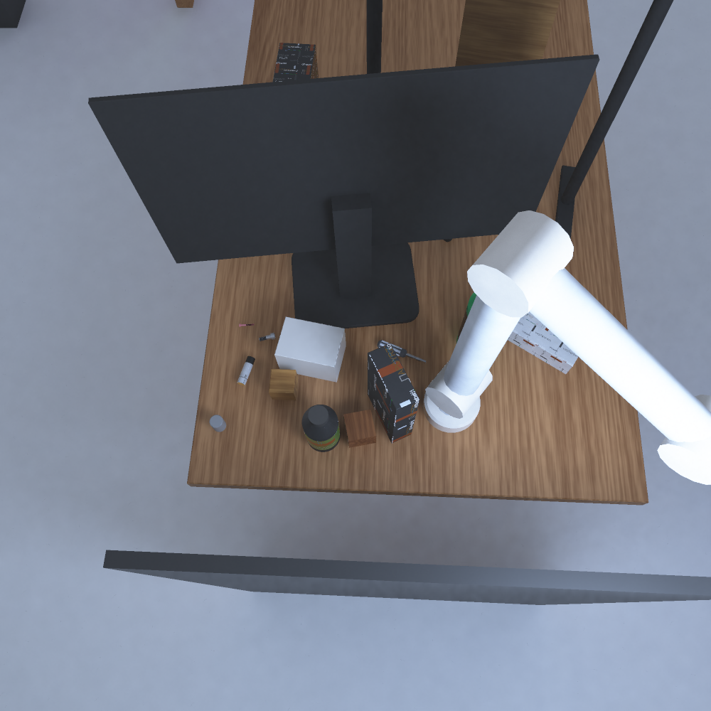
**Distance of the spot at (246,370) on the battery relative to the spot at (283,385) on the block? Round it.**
3 inches

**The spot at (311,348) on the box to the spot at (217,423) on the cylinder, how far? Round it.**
8 inches

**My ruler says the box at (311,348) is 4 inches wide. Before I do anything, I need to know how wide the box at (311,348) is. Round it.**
4 inches

